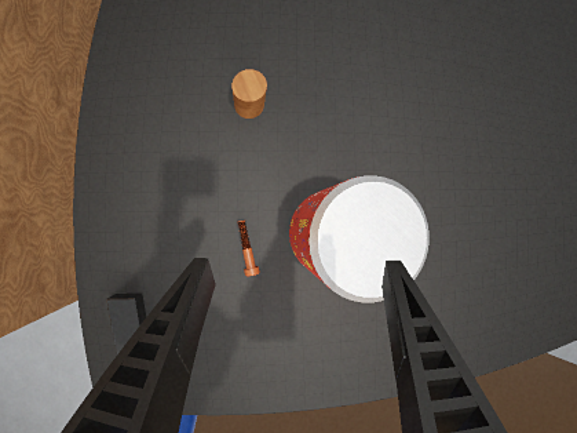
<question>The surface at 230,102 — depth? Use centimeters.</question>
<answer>29.2cm</answer>
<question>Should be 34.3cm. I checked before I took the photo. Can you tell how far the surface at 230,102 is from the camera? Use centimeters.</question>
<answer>34.3cm</answer>
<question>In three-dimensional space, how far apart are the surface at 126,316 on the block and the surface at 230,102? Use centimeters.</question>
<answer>23.7cm</answer>
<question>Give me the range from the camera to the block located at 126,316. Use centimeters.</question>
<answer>30.4cm</answer>
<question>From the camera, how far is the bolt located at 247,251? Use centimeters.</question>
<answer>33.2cm</answer>
